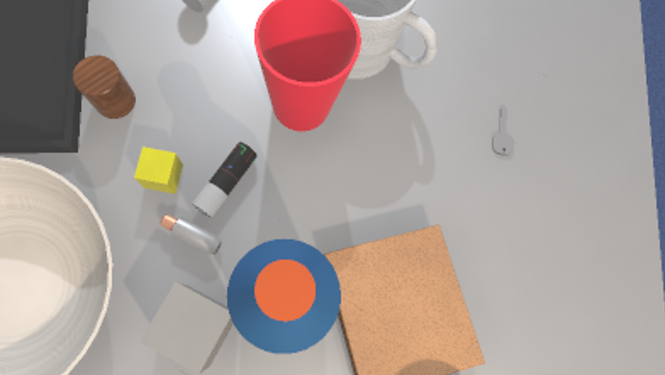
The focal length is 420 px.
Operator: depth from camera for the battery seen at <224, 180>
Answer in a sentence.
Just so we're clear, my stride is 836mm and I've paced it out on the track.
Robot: The battery seen at <224, 180> sits about 359mm away.
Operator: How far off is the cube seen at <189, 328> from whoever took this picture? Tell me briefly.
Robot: 292mm, roughly.
